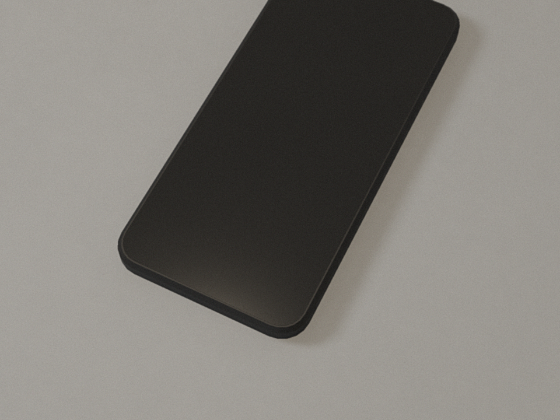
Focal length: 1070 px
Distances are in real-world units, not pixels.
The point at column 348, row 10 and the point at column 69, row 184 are 12.2 centimeters apart.
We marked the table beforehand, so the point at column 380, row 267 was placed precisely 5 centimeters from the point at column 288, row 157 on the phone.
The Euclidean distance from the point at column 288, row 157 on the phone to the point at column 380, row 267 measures 5 centimeters.
